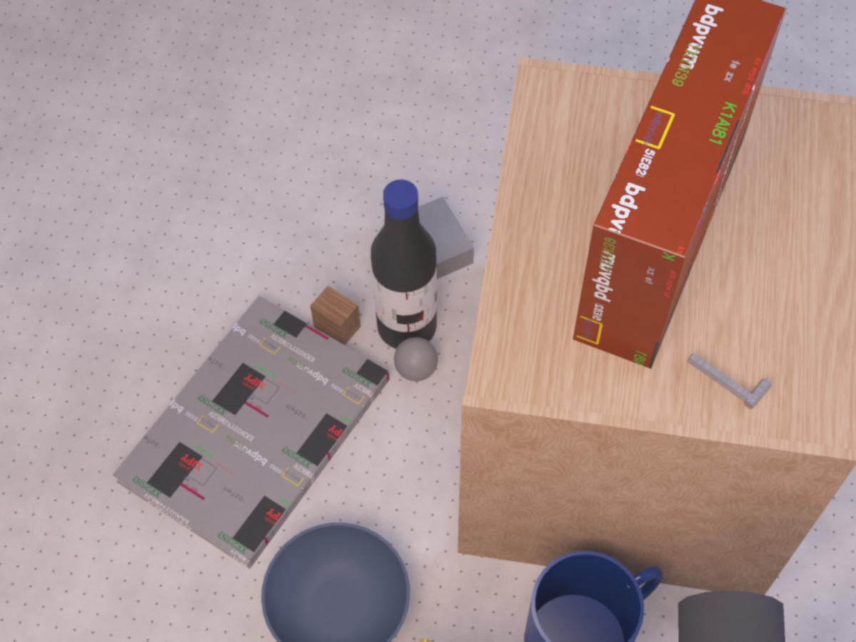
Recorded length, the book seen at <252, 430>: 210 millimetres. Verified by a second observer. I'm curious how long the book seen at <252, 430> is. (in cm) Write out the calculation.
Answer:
Real size = 21.0 cm, as given
So the length is 21.0 cm.
